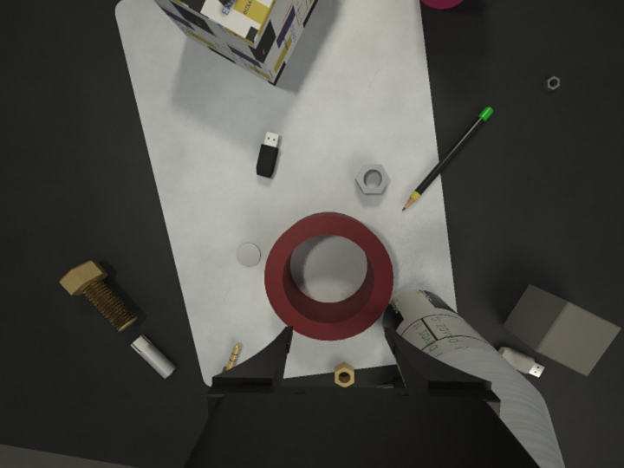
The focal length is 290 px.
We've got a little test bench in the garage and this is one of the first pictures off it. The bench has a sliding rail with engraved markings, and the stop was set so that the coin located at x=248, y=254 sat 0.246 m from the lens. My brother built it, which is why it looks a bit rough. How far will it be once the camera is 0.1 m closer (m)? That would be 0.146 m.
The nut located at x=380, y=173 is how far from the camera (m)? The camera is 0.221 m from the nut located at x=380, y=173.
